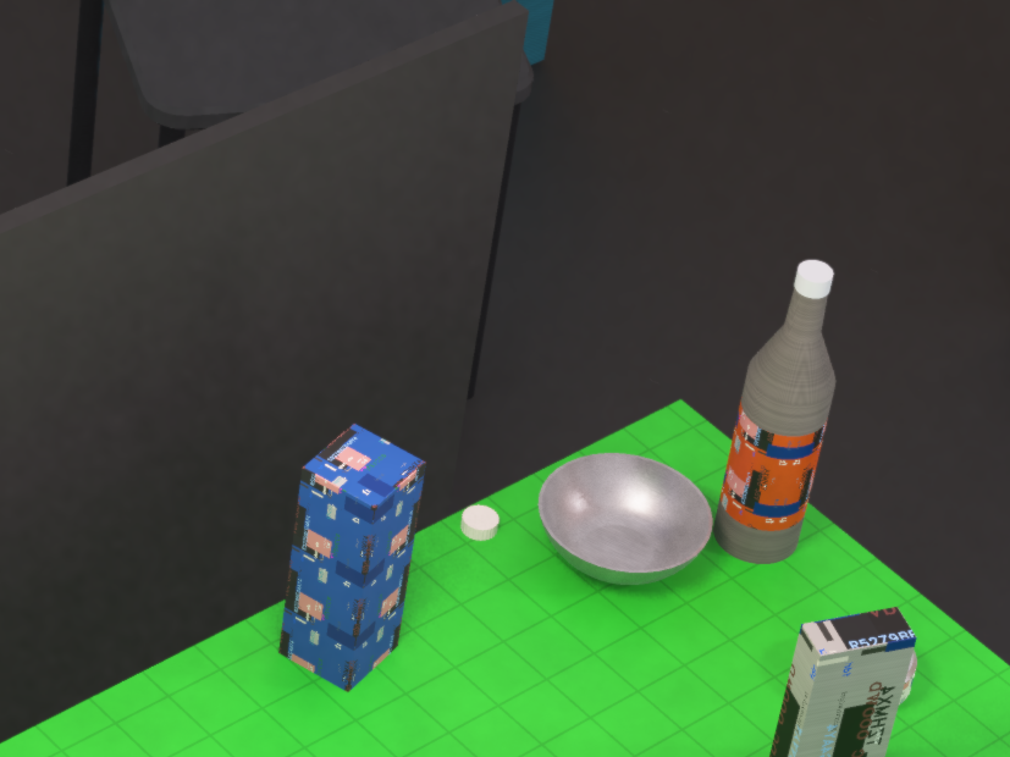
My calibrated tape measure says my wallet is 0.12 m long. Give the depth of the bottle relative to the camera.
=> 3.62 m
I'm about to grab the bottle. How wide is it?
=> 0.07 m
